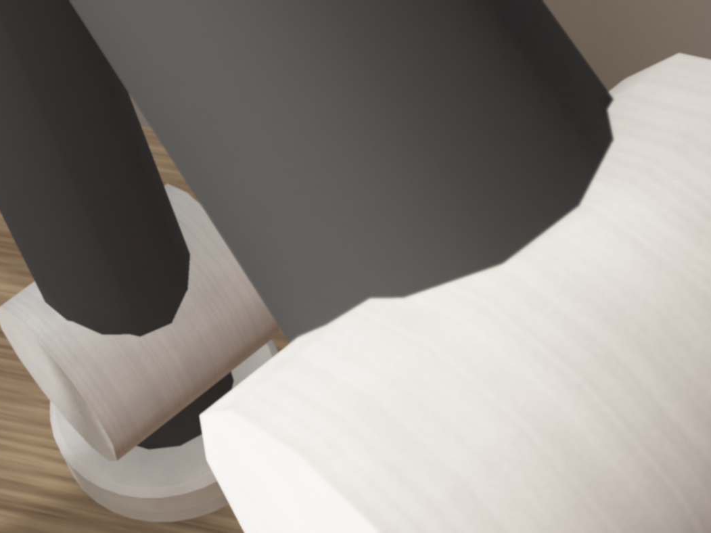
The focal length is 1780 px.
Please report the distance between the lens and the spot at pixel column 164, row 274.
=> about 85.7 cm
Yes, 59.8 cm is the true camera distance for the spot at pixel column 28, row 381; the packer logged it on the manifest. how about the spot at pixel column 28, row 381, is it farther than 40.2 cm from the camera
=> yes
